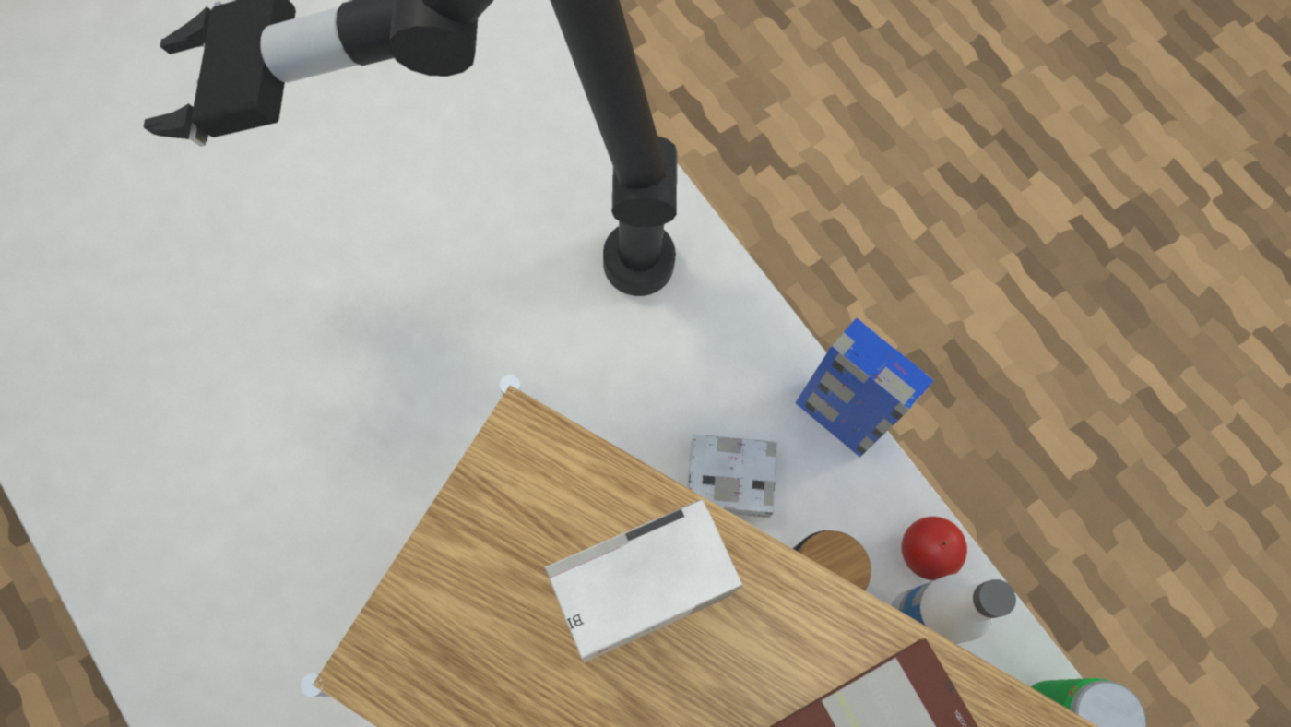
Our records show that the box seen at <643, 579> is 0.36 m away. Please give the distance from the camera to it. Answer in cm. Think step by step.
Depth = 36.0 cm, as given
Answer: 36.0 cm
